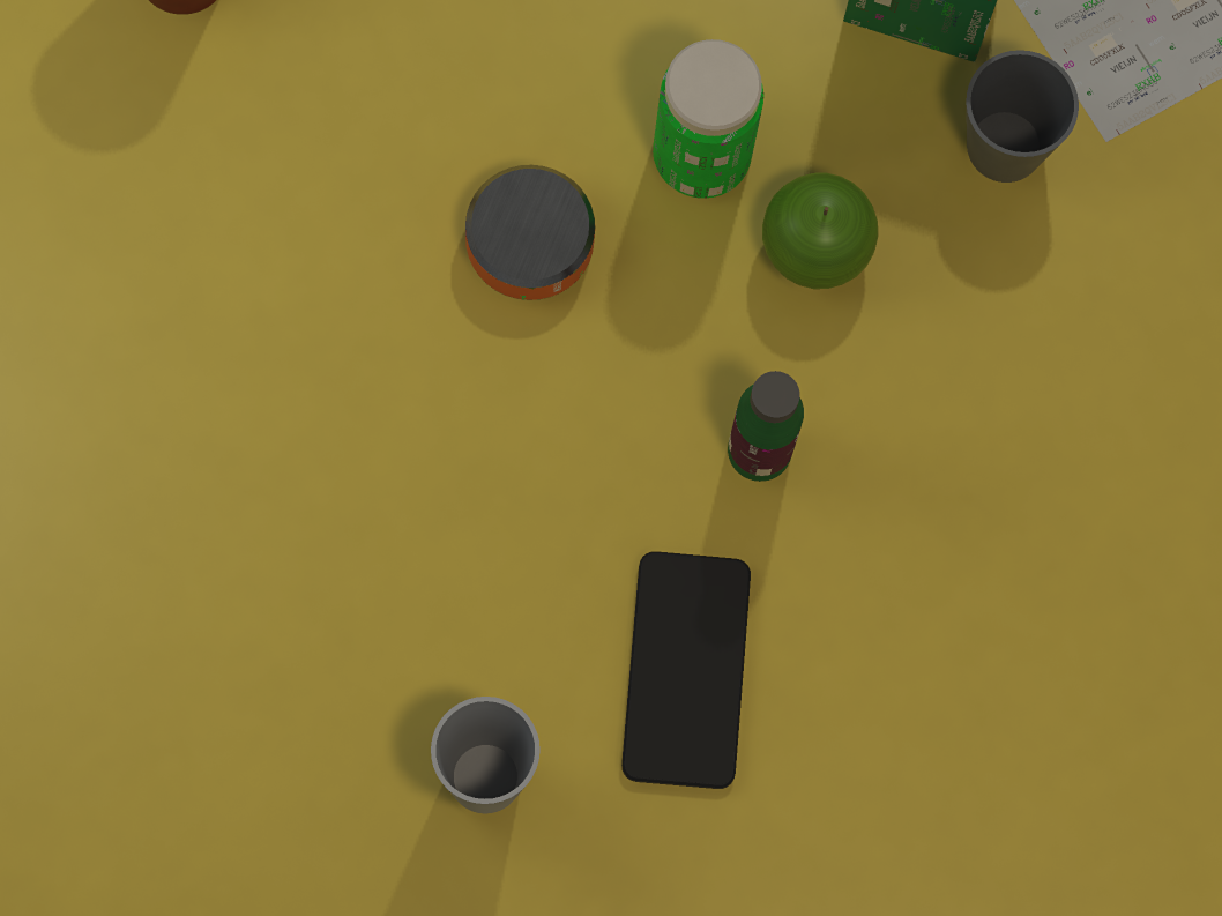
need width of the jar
About 0.06 m.
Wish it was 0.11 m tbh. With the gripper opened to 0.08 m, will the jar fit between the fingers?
Yes.
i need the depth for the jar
About 2.23 m.
